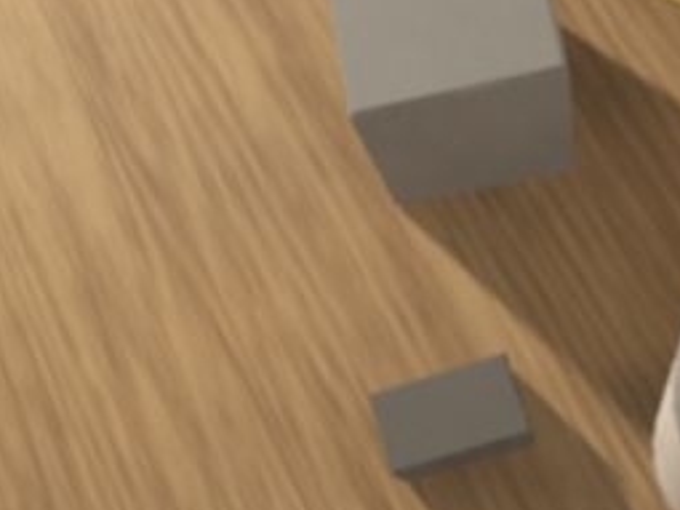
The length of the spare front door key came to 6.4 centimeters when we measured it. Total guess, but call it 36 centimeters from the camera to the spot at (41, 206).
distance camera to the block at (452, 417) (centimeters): 39
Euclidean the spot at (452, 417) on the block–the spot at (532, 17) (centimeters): 12
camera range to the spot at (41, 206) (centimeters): 46
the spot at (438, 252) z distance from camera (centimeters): 43
